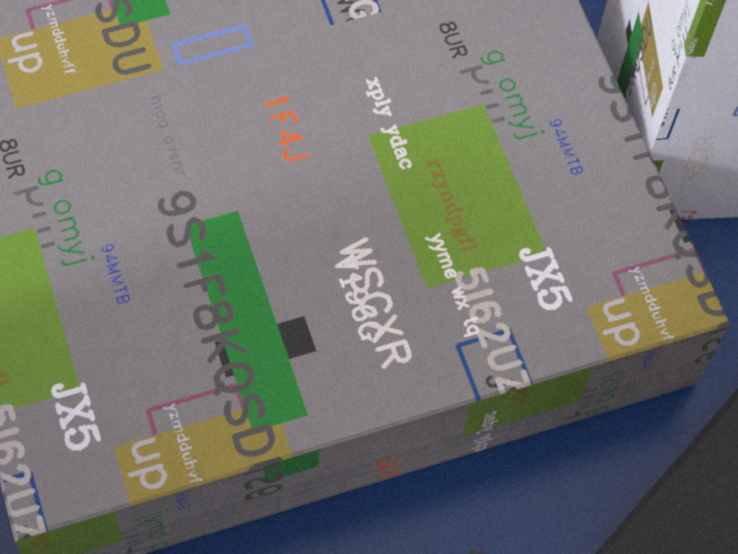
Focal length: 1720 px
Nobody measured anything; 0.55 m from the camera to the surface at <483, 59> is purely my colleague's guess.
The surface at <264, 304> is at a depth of 0.44 m.
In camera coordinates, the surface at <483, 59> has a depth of 0.47 m.
